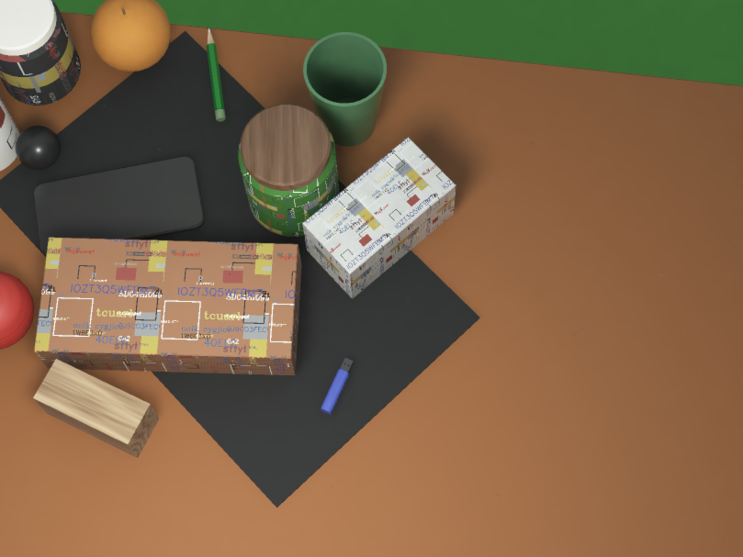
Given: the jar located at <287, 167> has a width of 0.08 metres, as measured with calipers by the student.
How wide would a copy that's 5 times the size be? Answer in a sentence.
It works out to 0.4 metres.

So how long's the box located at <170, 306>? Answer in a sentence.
It's 0.22 metres long.

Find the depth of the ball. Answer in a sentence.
It's 1.33 metres away.

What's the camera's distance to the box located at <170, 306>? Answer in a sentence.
The camera is 1.25 metres from the box located at <170, 306>.

